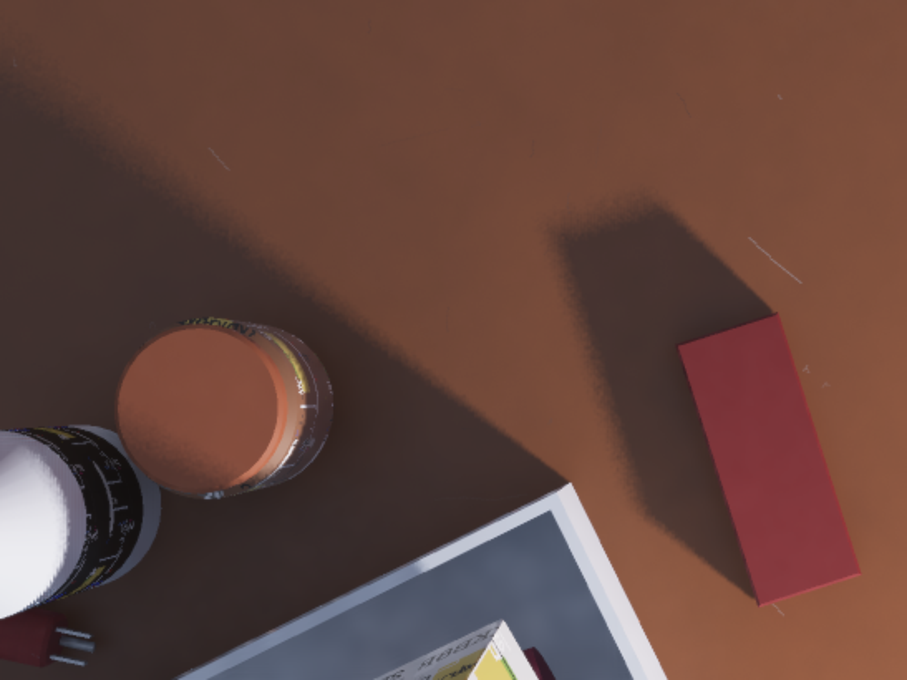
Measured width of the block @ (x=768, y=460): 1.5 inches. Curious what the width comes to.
1.5 inches
